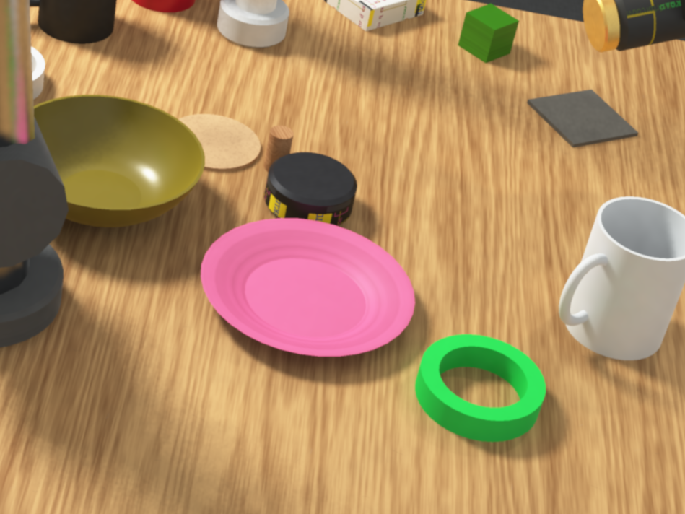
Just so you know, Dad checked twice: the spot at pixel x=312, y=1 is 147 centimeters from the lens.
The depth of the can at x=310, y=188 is 120 centimeters.
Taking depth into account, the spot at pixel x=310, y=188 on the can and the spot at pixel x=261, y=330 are 15 centimeters apart.
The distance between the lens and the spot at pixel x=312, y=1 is 147 centimeters.
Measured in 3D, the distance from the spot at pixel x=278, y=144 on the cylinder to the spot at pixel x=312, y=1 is 28 centimeters.
